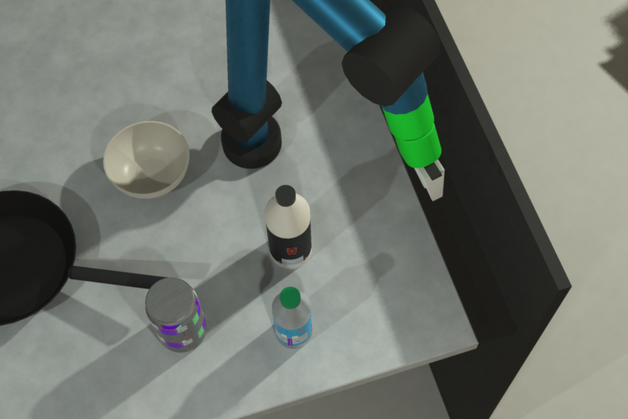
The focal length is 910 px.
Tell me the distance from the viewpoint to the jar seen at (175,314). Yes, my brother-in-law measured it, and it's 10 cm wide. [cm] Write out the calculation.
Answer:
Real size = 10.0 cm (from the question)
Endpoints: (151, 323), (200, 306)
Apparent size = √((200 − 151)² + (323 − 306)²) = 52 px
Depth = focal length × real size ÷ apparent size = 910 × 10.0 ÷ 52 = 175.0 cm
